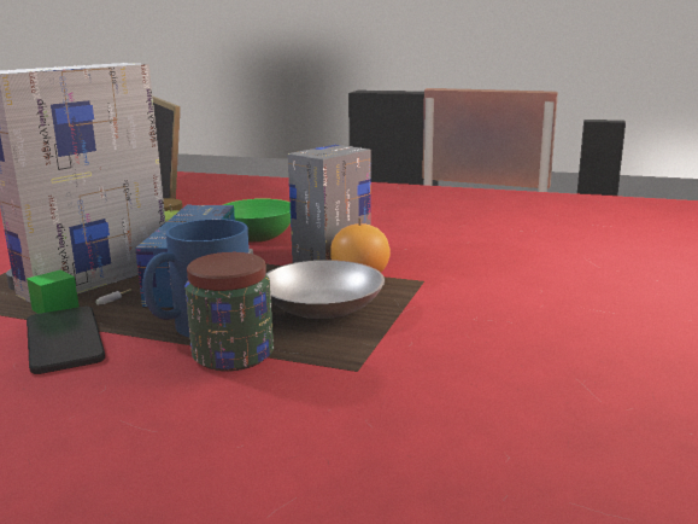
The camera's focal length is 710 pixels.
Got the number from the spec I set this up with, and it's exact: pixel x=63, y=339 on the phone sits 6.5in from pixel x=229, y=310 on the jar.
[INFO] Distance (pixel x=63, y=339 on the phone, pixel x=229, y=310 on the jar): 6.5in
